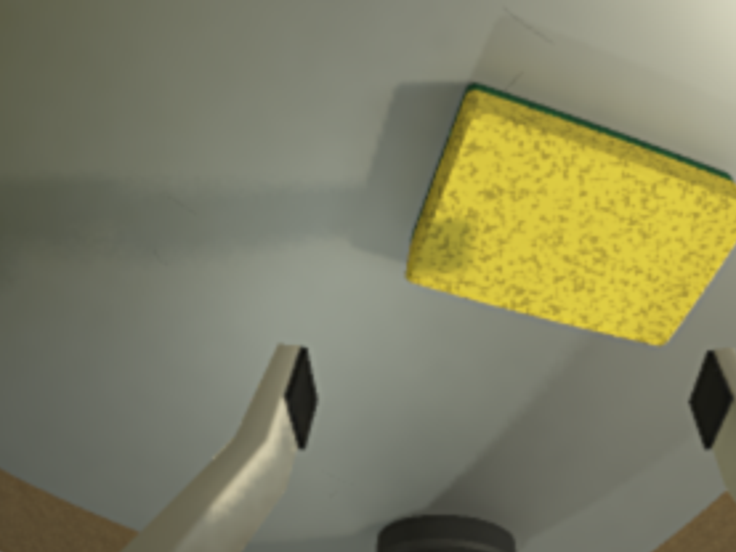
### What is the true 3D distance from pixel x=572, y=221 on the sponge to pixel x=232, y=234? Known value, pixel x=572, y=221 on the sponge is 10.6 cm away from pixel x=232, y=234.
10.6 cm

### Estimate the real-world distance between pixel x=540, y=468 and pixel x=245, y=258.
about 15.5 cm

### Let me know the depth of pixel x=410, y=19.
about 13.9 cm

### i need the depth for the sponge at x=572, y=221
about 14.4 cm

